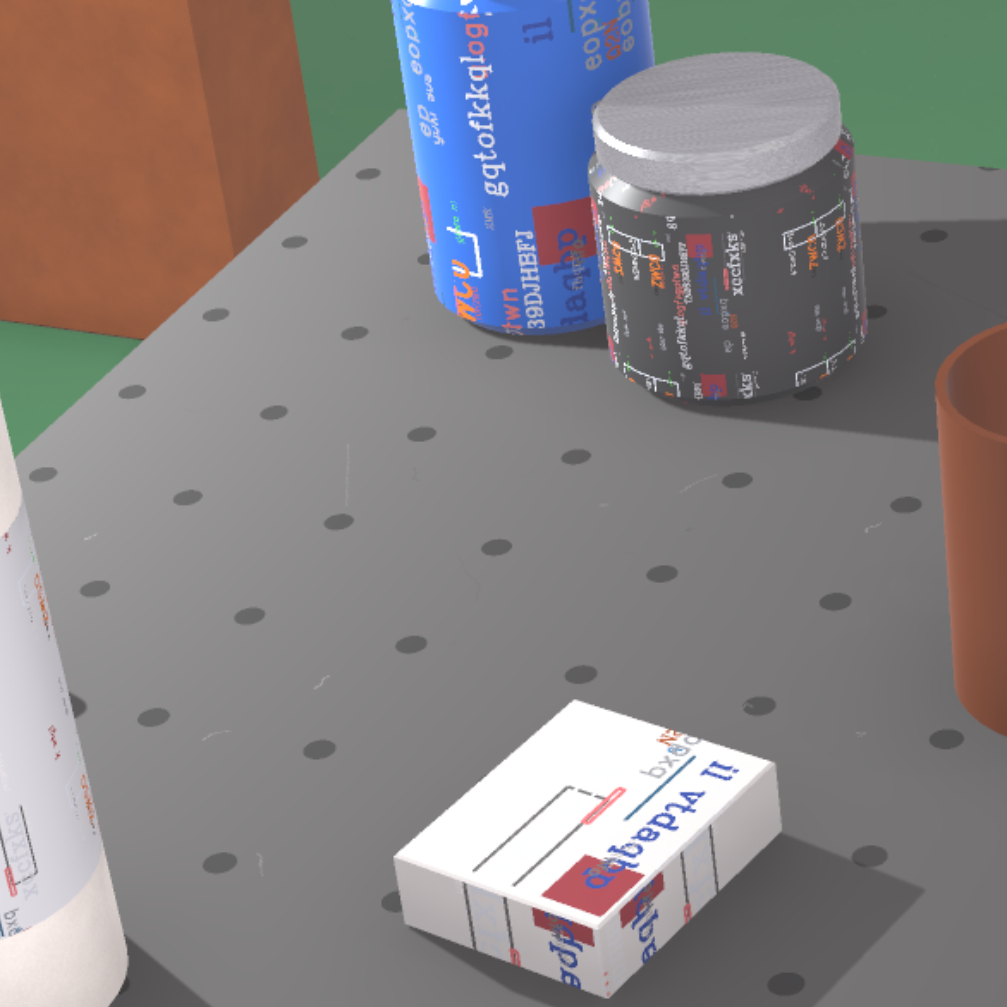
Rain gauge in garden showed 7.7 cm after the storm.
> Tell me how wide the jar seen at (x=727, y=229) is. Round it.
approx. 9 cm
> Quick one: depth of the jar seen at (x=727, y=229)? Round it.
approx. 116 cm
